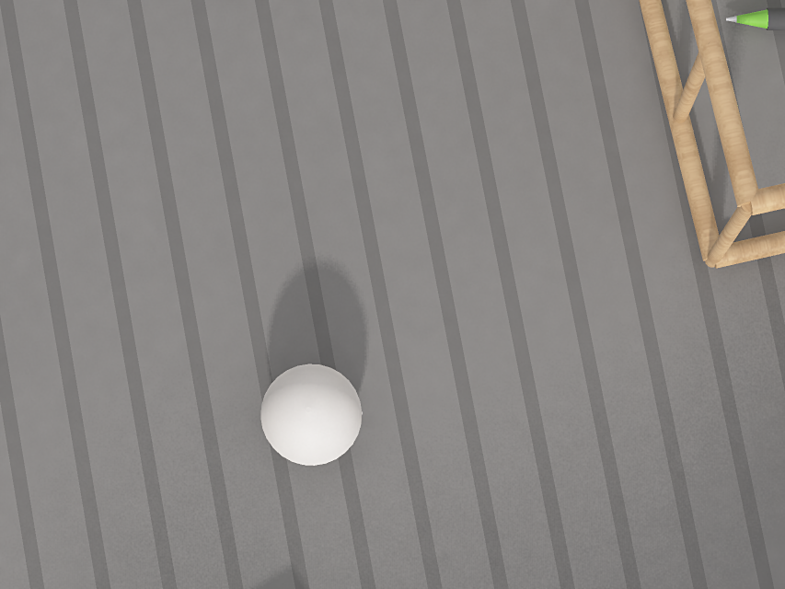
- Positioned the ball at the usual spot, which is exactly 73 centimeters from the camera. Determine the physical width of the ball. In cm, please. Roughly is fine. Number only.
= 3
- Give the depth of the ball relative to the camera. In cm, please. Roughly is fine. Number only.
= 73
